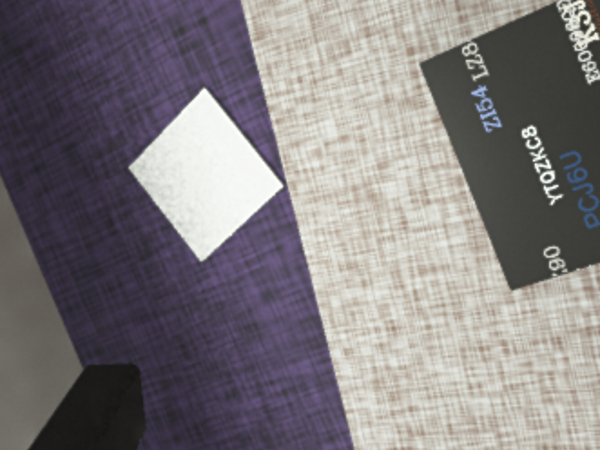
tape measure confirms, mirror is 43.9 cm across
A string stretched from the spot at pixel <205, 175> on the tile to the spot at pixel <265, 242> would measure 5.4 cm.
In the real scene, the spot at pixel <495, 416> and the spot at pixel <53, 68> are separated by 34.2 cm, point to point.
